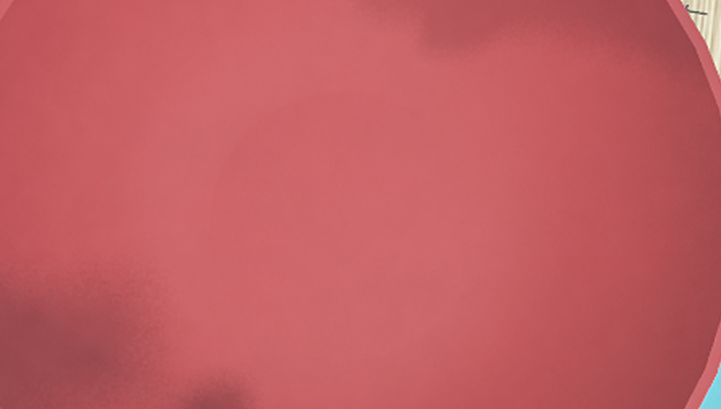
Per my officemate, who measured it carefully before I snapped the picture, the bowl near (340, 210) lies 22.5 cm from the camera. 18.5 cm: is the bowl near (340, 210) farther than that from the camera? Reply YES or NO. YES
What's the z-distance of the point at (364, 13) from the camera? Around 22.8 cm
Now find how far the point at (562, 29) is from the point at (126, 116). Around 11.7 cm
